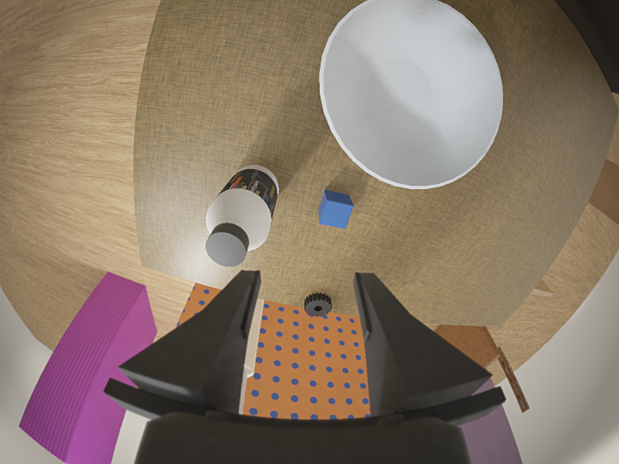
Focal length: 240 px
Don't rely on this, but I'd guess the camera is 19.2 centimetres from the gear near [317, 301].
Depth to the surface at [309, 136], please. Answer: Estimated at 23.4 centimetres.
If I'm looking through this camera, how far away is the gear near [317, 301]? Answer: About 33.9 centimetres.
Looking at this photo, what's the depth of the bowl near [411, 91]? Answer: Depth: 20.4 centimetres.
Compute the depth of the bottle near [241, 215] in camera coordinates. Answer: Depth: 17.3 centimetres.
